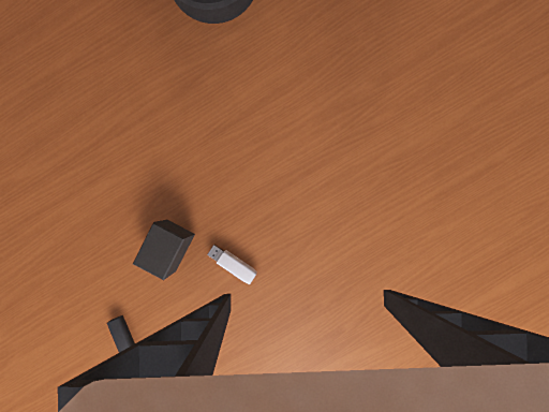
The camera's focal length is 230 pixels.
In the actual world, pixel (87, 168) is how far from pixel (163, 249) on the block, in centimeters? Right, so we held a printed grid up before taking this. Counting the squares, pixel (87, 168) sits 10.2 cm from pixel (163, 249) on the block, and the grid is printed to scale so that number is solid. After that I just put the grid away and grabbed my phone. I get 10.2 cm.
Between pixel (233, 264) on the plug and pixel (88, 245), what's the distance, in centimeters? It comes to 12.8 cm.
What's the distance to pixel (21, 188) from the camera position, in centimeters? The depth is 19.8 cm.
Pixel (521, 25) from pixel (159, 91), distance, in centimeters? Straight line: 30.2 cm.
